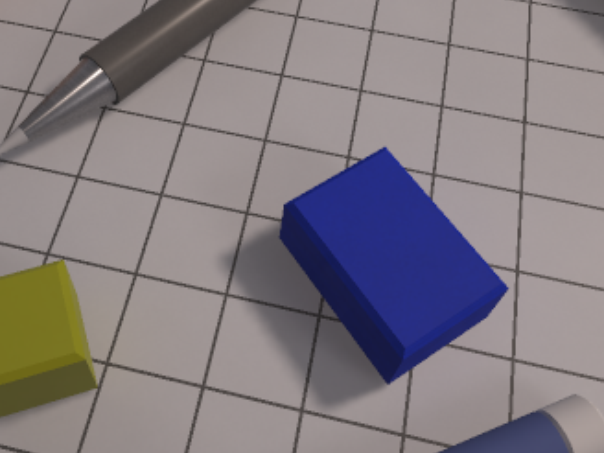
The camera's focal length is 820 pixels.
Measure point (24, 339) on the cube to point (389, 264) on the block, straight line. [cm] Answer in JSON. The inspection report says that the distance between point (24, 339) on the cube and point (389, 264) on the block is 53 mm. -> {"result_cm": 5.3}
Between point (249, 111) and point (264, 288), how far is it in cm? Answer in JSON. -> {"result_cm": 3.5}
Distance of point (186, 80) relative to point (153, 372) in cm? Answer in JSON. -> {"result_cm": 5.6}
